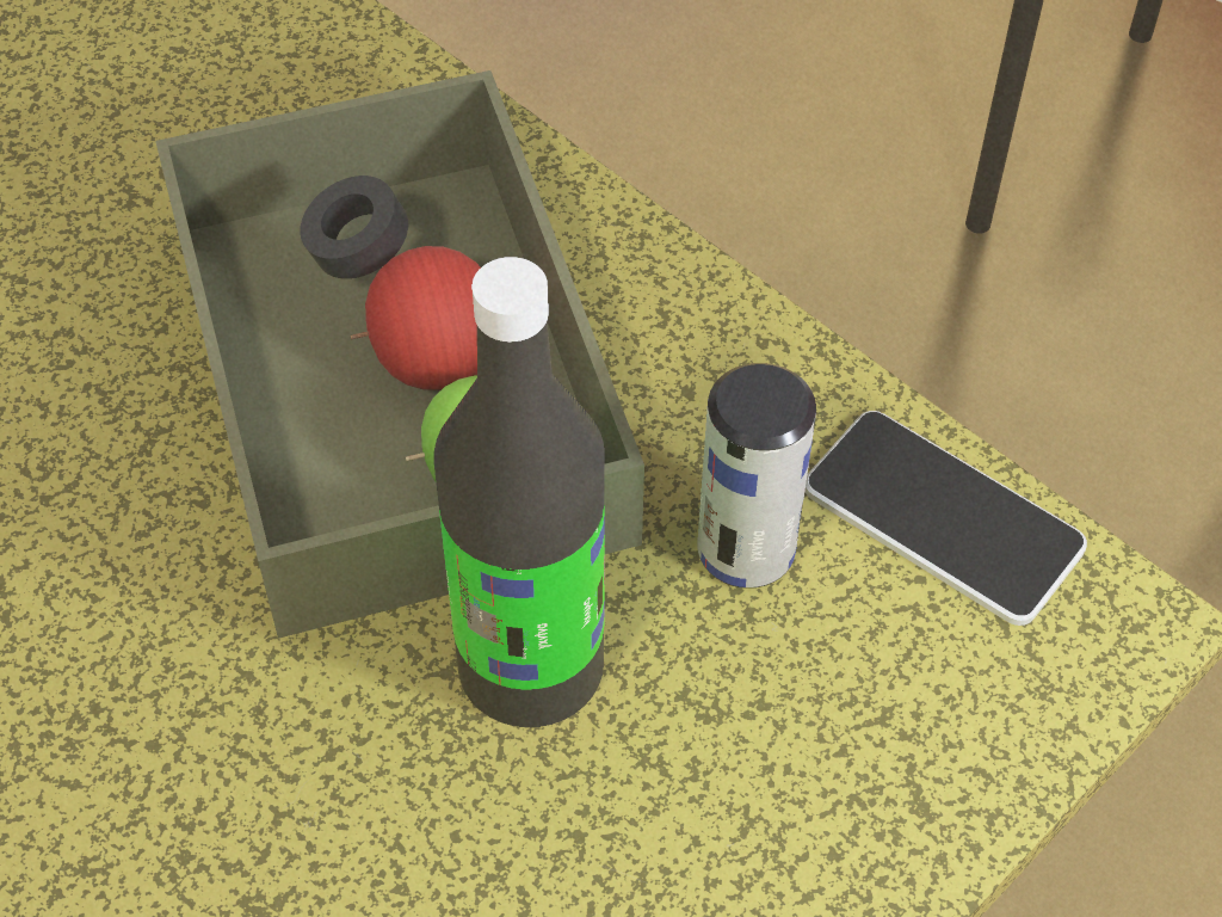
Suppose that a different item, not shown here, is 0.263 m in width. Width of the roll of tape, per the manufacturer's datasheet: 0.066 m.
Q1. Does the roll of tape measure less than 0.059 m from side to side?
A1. No.

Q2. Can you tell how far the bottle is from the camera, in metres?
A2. Approx. 1.019 m.

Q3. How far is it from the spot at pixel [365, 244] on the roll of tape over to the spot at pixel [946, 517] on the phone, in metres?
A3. Approx. 0.412 m.

